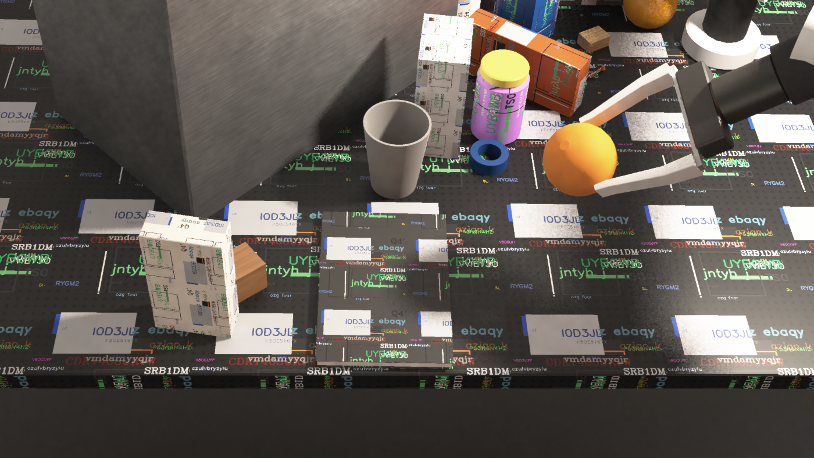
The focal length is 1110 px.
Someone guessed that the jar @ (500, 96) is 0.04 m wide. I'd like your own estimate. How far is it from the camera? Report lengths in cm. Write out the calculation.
True span: about 6.8 cm
Edges: (475, 91), (525, 100)
Span in pixels = sqrt((525 - 475)^2 + (100 - 91)^2) = 51 px
Distance = focal length * true span / span in pixels = 1110 * 6.8 / 51 = 148.0 cm
